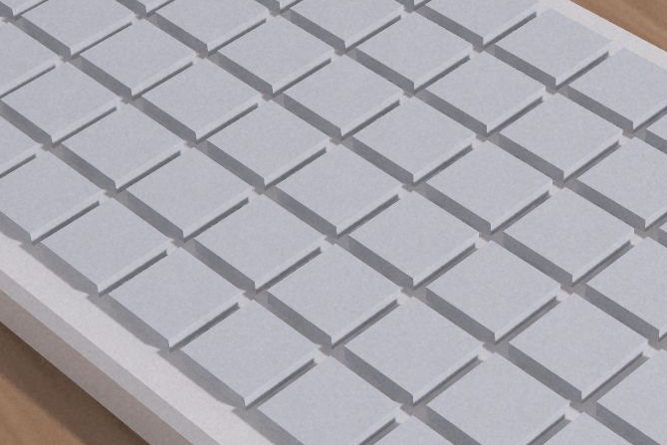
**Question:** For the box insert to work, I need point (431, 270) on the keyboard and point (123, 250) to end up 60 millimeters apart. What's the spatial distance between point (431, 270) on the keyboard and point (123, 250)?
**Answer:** 53 millimeters

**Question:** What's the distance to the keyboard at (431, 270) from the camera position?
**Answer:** 331 millimeters

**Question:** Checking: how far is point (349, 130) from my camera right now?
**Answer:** 361 millimeters

